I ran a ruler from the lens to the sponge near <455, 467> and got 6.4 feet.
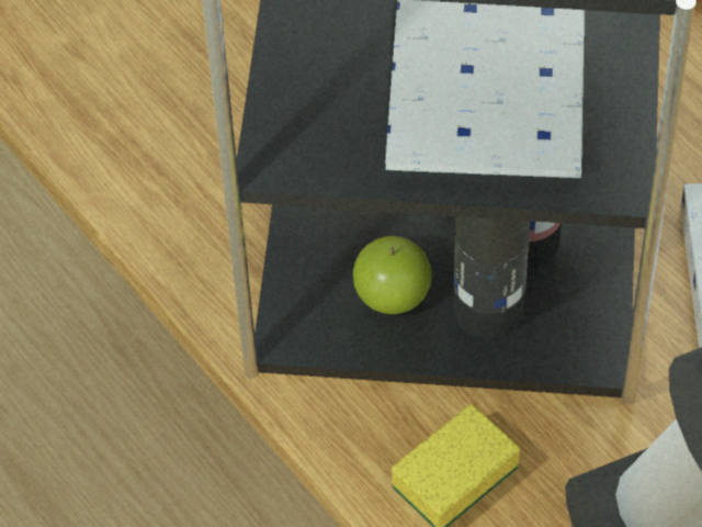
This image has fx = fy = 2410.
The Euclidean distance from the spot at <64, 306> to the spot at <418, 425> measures 3 feet.
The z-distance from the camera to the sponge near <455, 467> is 6.4 feet.
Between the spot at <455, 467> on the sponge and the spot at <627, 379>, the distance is 0.5 feet.
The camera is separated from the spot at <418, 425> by 6.6 feet.
